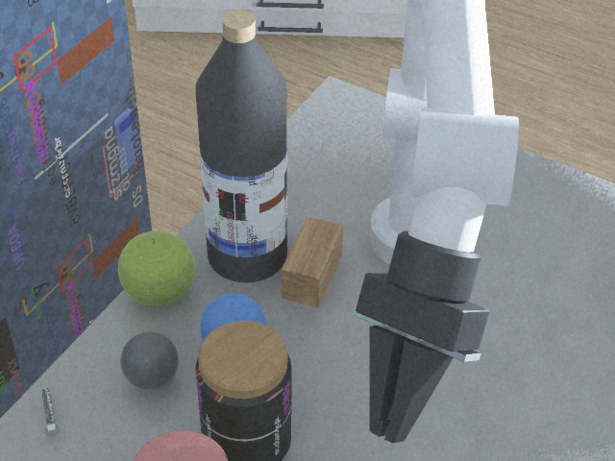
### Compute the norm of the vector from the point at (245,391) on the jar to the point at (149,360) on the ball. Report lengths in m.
Around 0.158 m.

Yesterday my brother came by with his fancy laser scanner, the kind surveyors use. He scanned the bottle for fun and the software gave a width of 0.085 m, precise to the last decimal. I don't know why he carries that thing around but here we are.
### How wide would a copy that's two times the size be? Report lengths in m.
That would be 0.17 m.

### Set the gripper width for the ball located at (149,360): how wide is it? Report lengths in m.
0.055 m

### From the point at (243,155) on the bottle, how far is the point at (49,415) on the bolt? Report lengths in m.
Straight line: 0.312 m.

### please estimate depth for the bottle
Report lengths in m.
1.129 m from the camera.

